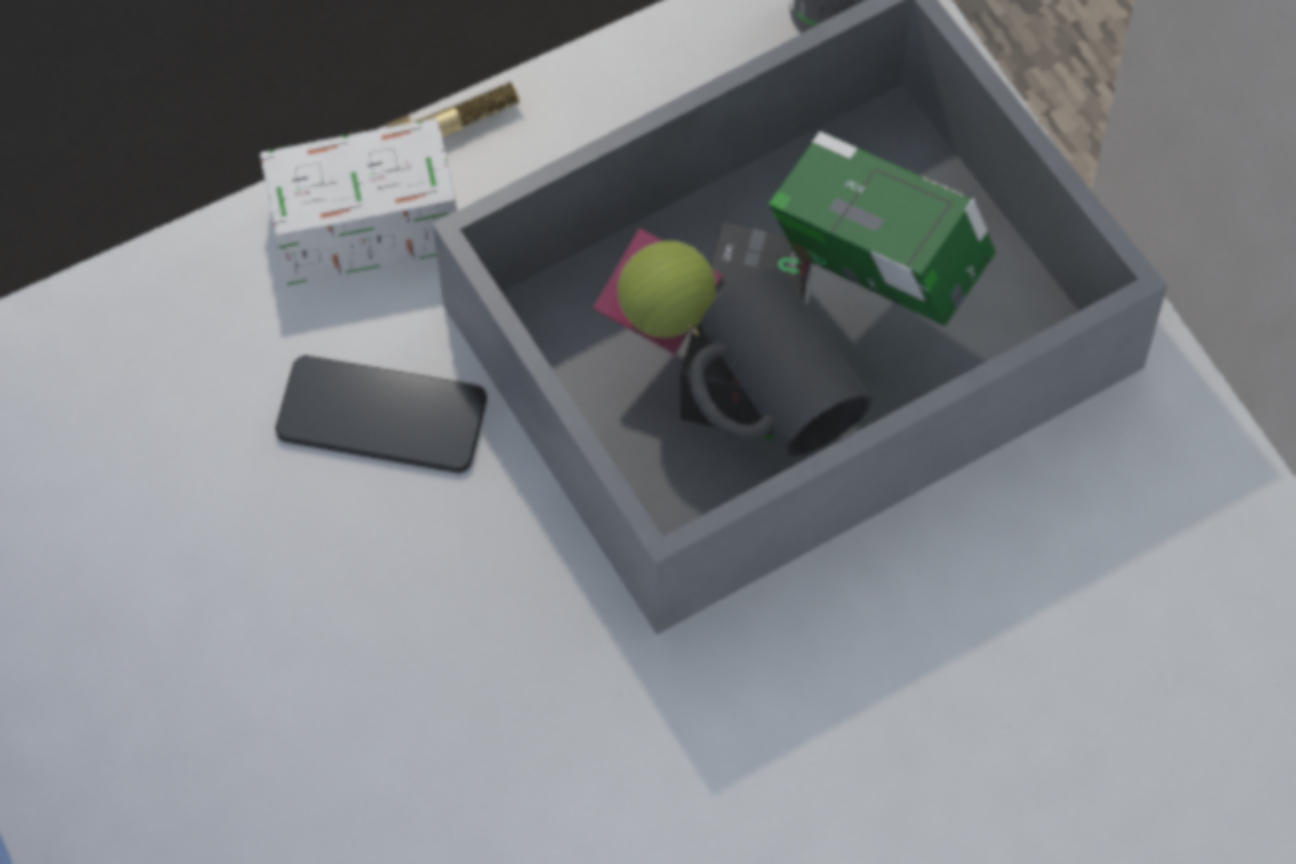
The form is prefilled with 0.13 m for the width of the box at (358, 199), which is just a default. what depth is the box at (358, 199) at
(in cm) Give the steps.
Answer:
Physical size ≈ 13.0 cm
Opposite edges: (273, 219), (450, 184)
Size in pixels = √((450 − 273)² + (219 − 184)²) = 180 px
Focal length ≈ 3090 px
Depth = focal length × physical size ÷ size in pixels = 3090 × 13.0 ÷ 180 = 223.2 cm
